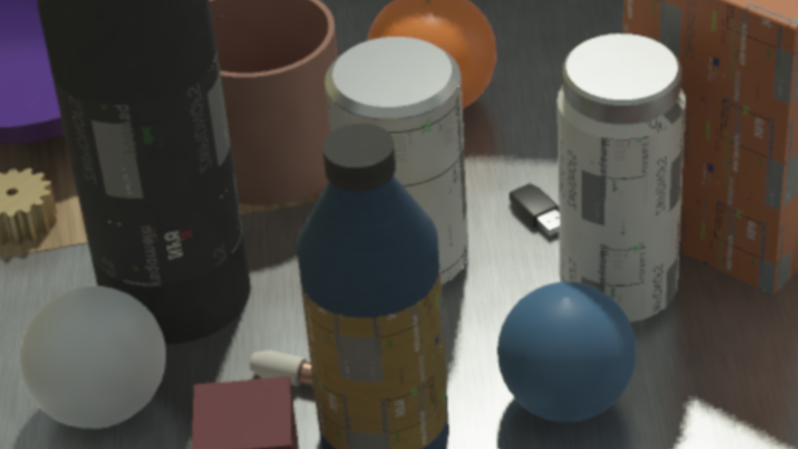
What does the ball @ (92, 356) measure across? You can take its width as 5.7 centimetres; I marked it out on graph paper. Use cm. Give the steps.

Physical size ≈ 5.7 cm (as stated)
No estimate is needed, so the answer is 5.7 cm.
